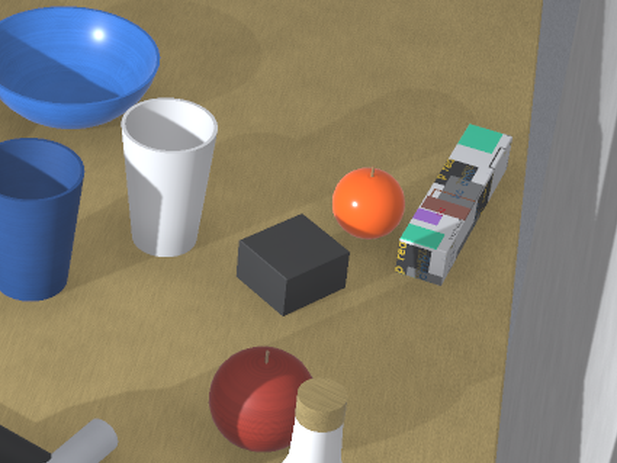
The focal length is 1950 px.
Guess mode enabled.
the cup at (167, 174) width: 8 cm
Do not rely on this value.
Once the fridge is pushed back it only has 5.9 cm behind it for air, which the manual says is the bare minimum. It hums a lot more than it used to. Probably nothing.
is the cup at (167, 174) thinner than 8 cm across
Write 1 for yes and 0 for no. 1
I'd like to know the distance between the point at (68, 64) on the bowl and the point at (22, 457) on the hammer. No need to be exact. 53 cm
